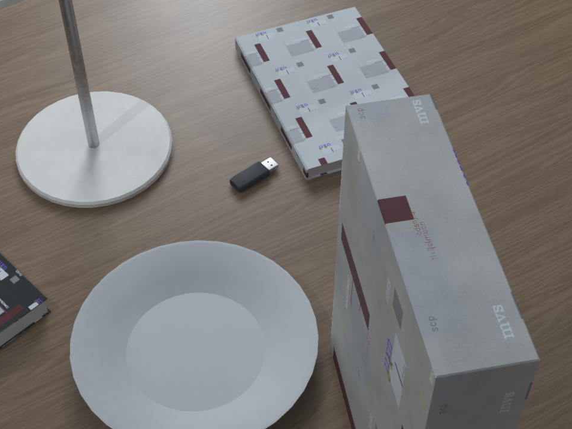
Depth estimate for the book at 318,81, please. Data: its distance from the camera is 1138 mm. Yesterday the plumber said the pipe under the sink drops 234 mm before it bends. 1138 mm.
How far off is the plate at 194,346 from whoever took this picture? About 937 mm.
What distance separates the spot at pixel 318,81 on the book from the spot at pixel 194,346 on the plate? About 350 mm.
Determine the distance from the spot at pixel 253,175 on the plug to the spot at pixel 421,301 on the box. About 479 mm.
